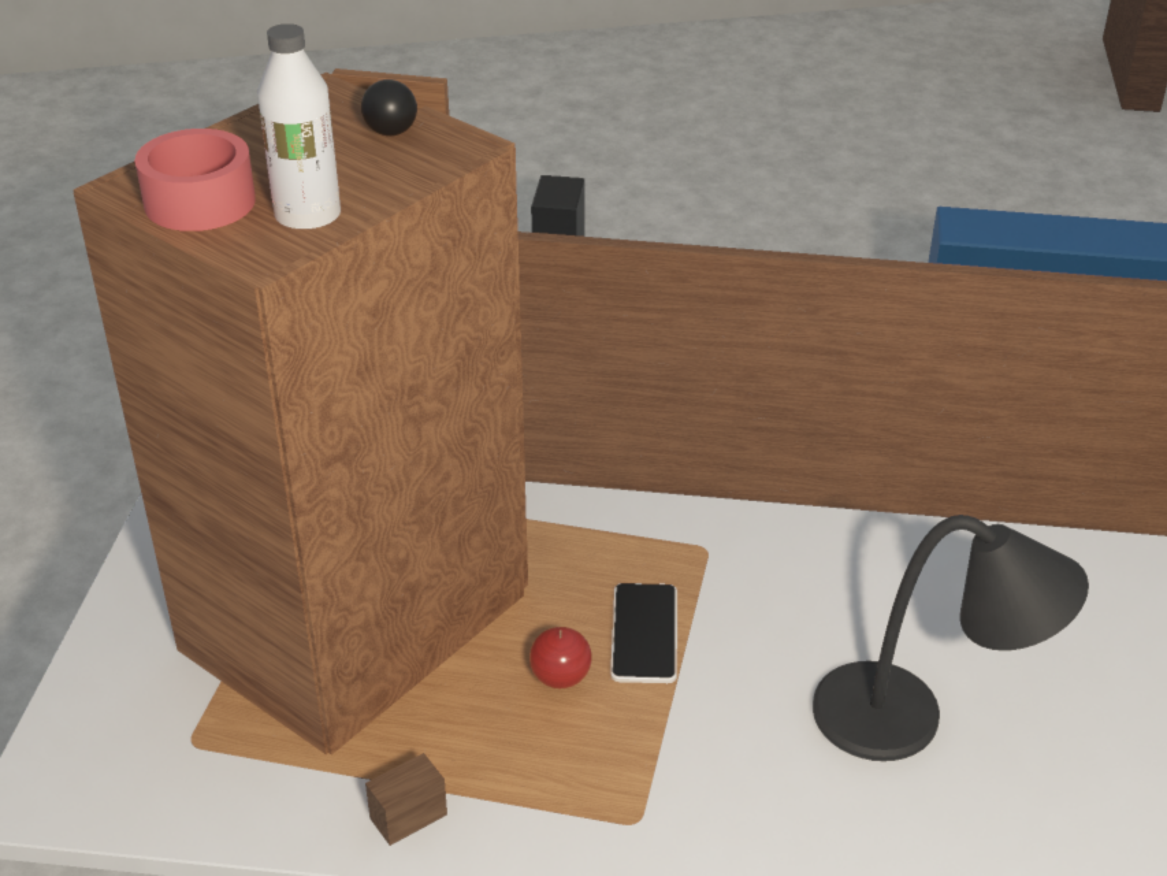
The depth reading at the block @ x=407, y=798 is 5.3 feet.
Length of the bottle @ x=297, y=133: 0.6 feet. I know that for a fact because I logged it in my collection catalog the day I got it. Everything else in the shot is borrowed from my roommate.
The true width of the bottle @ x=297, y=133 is 0.2 feet.
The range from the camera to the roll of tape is 4.7 feet.
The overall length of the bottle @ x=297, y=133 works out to 0.6 feet.
